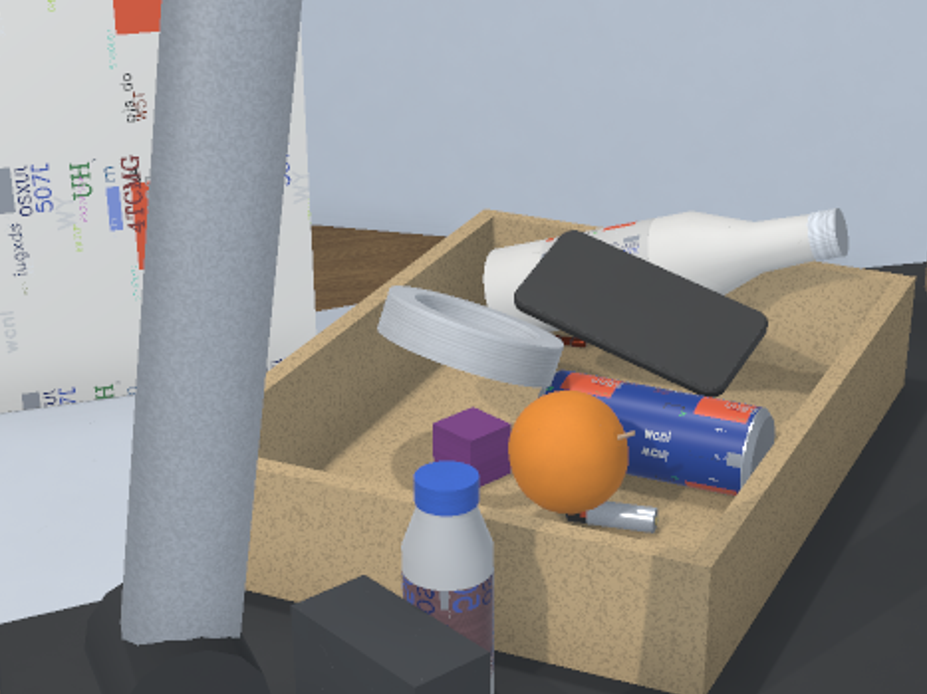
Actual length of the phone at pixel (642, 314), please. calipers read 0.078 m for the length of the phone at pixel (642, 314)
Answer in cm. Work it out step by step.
Actual span = 7.8 cm (from the question)
There's nothing to calculate: the length is 7.8 cm.
